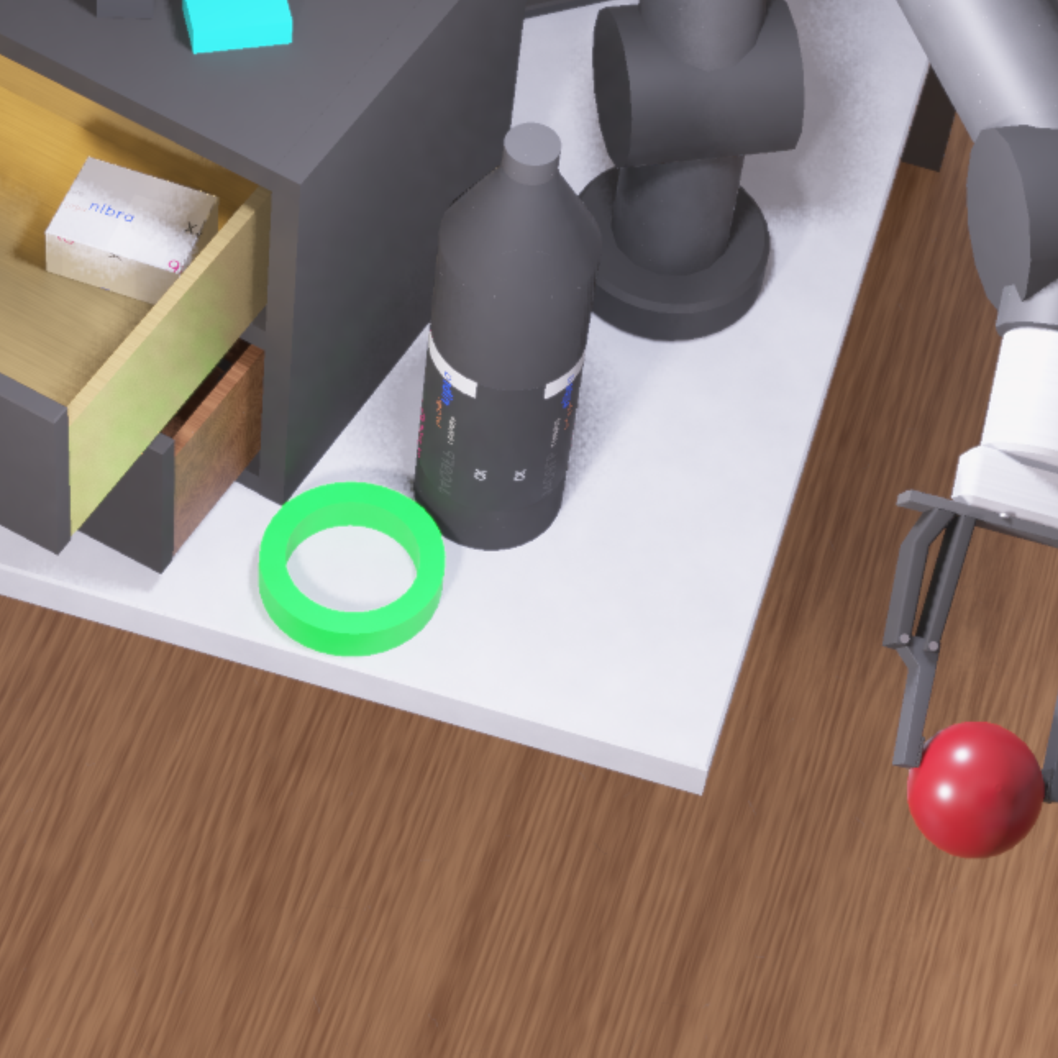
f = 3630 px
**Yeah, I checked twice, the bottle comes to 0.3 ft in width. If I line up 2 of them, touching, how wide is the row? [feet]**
0.6 ft

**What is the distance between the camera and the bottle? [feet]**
6.9 ft

